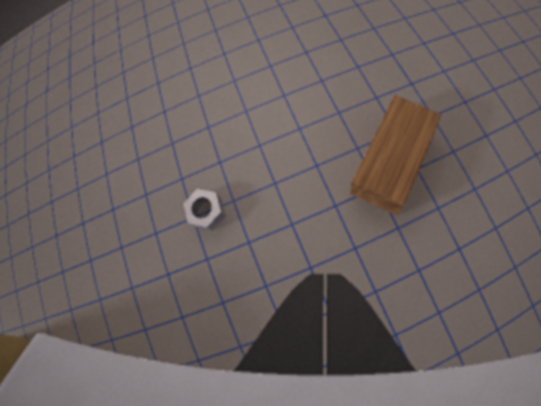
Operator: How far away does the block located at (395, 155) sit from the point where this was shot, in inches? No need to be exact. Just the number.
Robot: 9
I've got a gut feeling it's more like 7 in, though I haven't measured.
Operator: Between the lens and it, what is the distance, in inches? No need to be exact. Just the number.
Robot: 9
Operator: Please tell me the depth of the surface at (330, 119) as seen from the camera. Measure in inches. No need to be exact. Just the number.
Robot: 11
